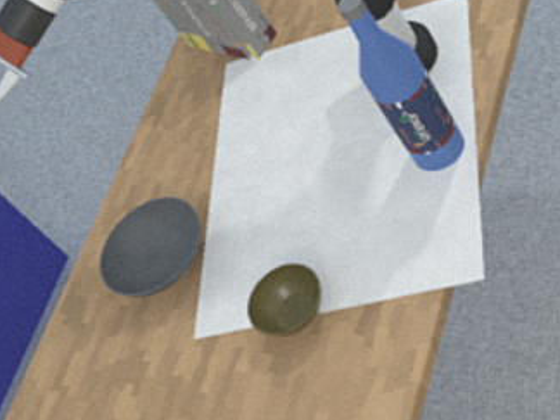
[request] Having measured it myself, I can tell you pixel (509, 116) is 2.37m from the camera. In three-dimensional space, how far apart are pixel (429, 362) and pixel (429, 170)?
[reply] 0.24m
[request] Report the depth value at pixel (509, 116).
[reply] 2.37m
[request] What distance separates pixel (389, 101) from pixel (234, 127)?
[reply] 0.34m
